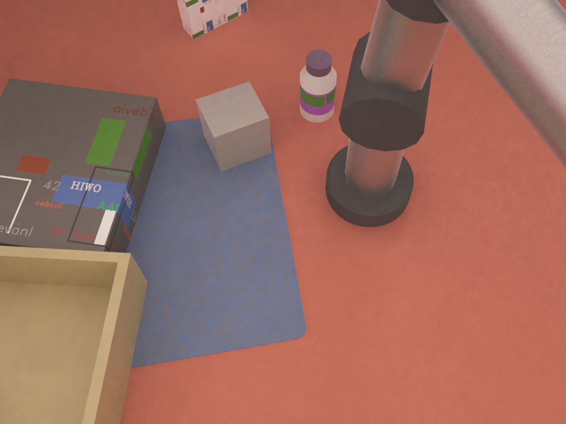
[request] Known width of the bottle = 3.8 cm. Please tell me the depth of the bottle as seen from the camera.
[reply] 64.1 cm
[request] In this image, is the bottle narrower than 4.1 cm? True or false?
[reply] true
